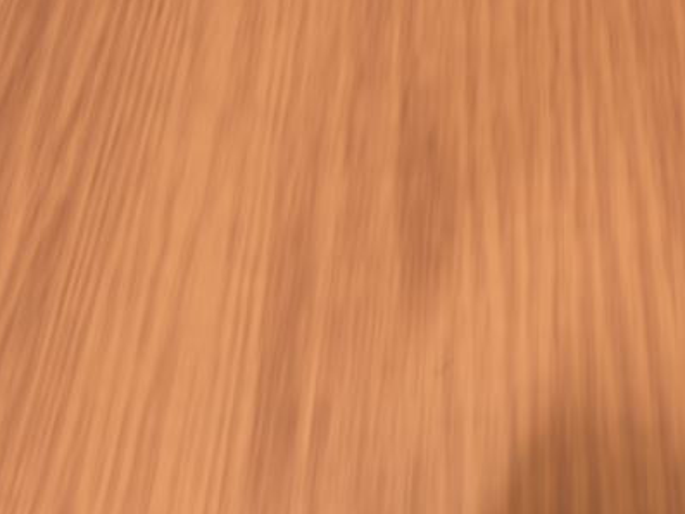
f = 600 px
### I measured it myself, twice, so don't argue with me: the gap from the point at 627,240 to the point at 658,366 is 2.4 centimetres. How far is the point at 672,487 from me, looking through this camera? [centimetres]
8.3 centimetres

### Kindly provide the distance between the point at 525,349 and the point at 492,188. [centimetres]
3.4 centimetres

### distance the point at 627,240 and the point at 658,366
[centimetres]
2.4 centimetres

